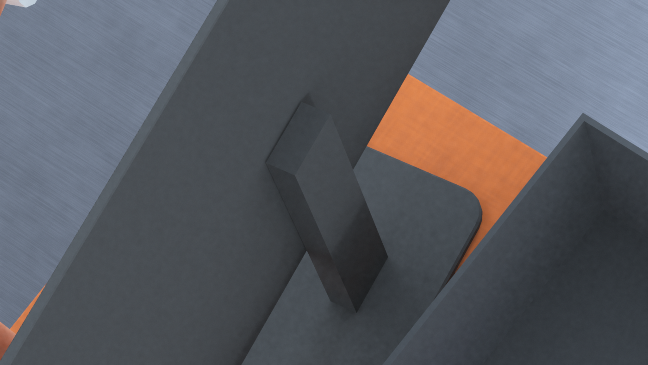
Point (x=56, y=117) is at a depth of 3.3 meters.
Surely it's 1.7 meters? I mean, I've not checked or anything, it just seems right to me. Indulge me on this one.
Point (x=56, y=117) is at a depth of 3.3 meters.
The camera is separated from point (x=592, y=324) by 2.3 meters.
